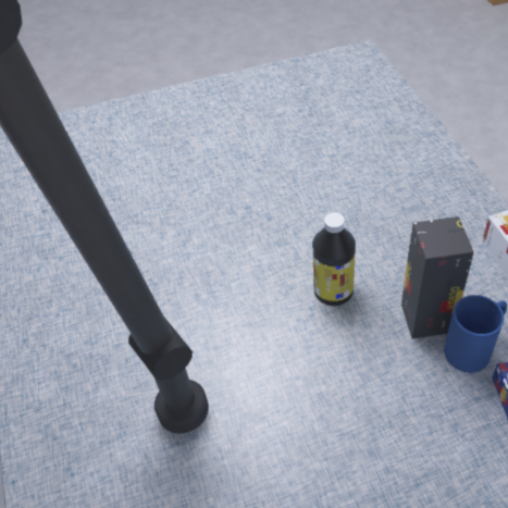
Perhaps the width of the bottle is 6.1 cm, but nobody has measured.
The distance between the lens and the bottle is 103.6 cm.
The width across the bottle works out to 6.6 cm.
